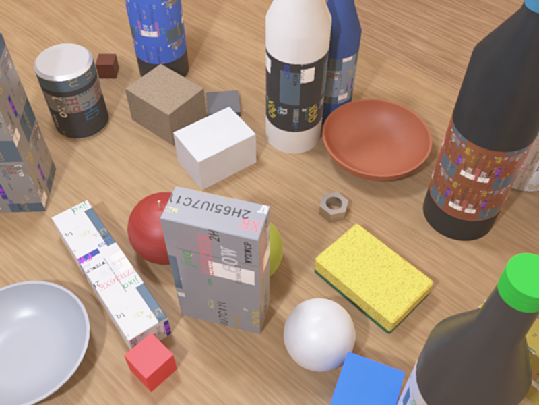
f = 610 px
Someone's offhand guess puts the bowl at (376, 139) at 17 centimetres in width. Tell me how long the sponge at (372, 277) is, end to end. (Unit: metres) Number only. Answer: 0.115
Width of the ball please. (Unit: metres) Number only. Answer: 0.069
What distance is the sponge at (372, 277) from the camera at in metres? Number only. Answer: 0.664
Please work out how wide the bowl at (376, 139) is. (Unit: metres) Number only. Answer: 0.14
